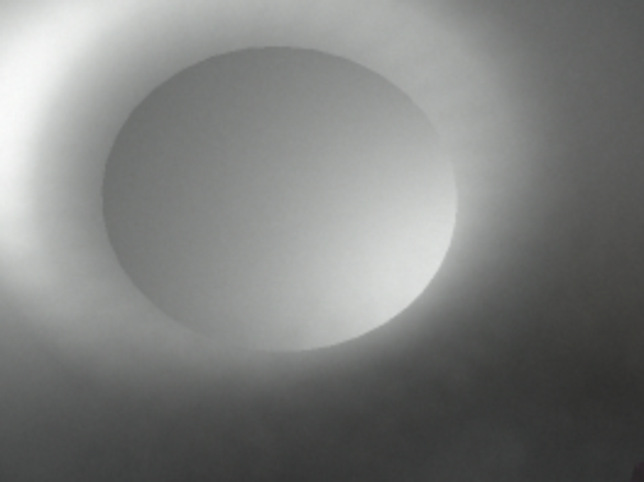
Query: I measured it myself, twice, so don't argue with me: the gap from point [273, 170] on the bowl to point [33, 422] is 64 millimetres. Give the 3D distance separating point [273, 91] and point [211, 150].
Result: 14 millimetres
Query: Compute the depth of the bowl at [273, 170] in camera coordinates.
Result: 120 millimetres
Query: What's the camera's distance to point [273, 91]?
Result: 112 millimetres
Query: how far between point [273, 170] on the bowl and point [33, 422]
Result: 64 millimetres
